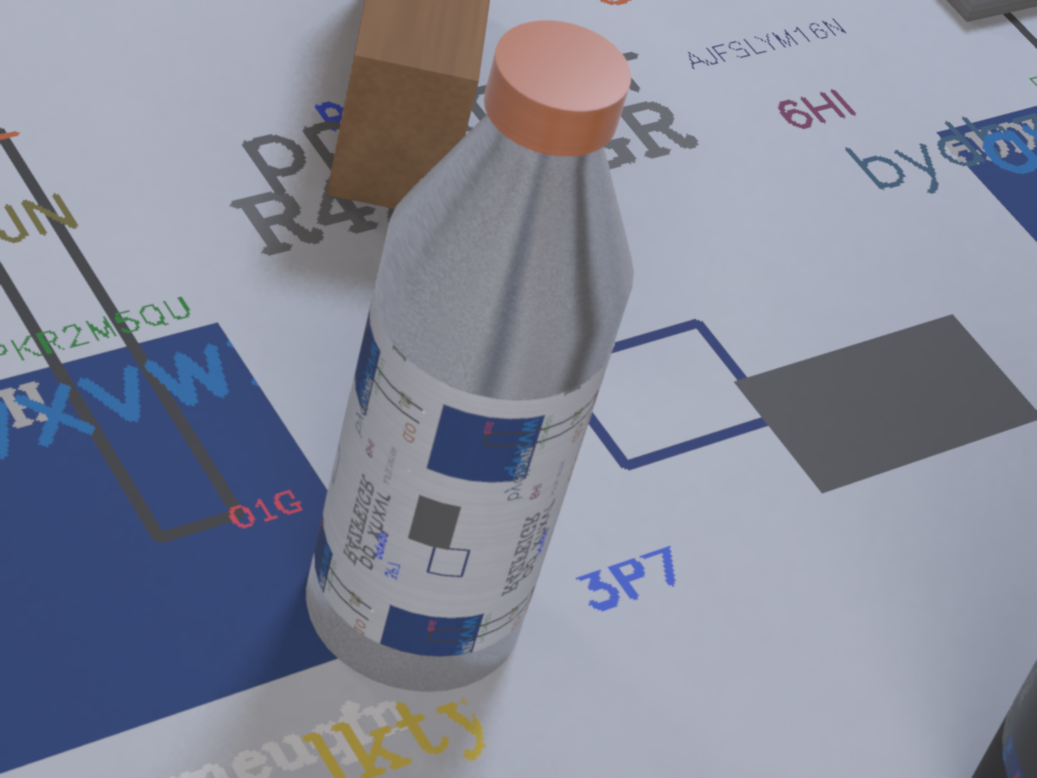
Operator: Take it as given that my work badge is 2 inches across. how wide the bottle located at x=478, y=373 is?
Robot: Around 2 inches.
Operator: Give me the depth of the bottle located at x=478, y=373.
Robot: Around 23 inches.
